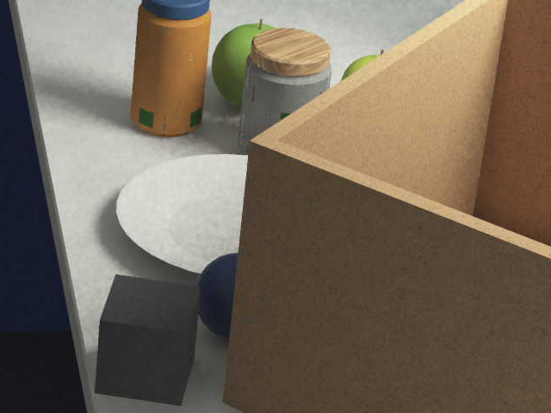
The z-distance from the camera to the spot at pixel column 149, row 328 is 1.62 m.
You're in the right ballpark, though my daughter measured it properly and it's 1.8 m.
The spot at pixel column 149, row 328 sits 1.8 m from the camera.
